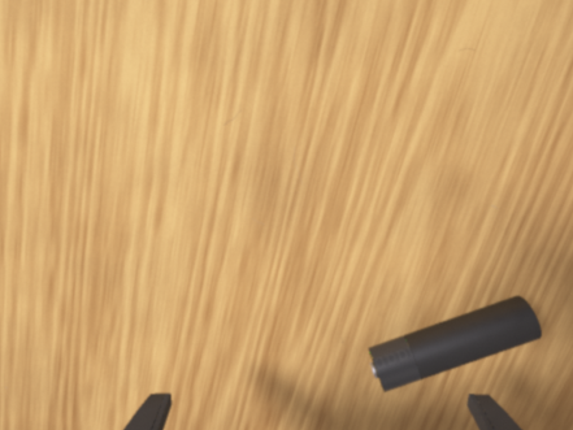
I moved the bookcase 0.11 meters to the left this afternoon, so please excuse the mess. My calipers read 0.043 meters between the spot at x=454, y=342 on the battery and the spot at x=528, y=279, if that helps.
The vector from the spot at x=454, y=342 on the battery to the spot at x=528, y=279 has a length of 0.043 meters.
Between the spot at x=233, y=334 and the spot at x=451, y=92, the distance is 0.124 meters.
